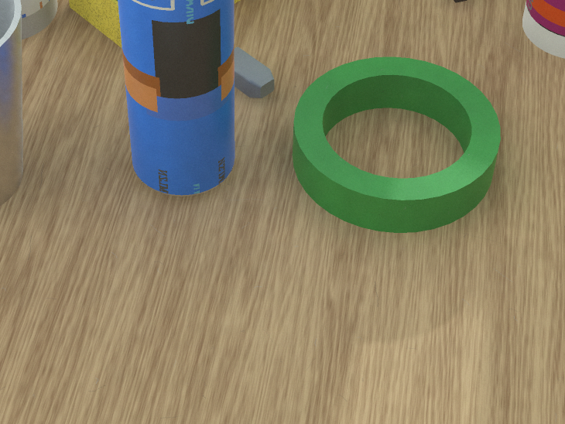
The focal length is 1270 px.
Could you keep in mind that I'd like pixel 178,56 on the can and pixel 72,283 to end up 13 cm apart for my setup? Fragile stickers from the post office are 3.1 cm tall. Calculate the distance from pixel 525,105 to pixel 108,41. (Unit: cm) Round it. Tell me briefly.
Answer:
Approximately 24 cm.
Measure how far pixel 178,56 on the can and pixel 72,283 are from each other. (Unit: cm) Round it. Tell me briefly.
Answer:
Estimated: 12 cm.
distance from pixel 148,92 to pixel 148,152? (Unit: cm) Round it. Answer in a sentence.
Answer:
It's about 4 cm.
